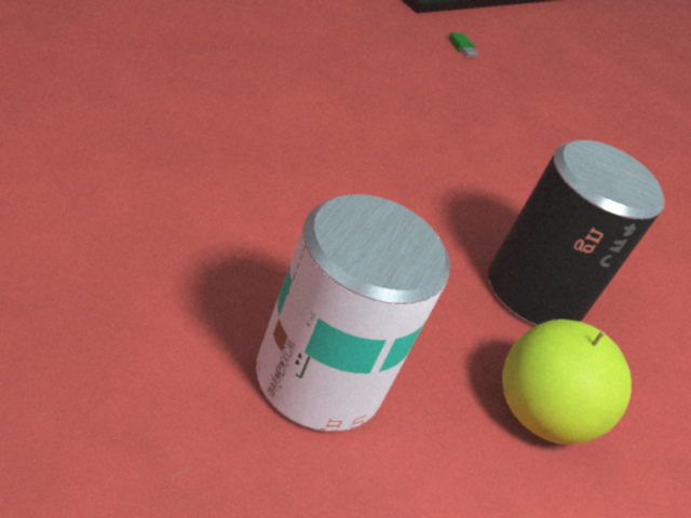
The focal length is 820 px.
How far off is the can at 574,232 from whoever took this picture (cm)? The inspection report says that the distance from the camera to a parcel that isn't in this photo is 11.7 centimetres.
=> 49.5 centimetres
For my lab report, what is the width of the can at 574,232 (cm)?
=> 7.1 centimetres
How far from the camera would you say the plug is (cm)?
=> 81.5 centimetres
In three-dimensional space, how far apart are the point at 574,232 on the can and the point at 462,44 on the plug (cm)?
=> 37.7 centimetres
